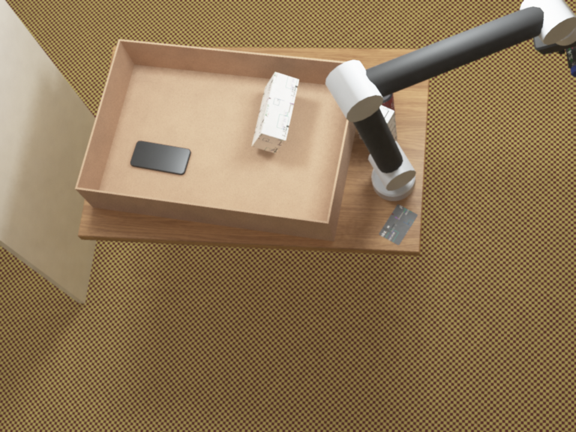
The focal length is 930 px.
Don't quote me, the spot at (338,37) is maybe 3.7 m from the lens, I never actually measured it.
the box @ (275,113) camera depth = 2.2 m
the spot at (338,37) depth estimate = 3.1 m
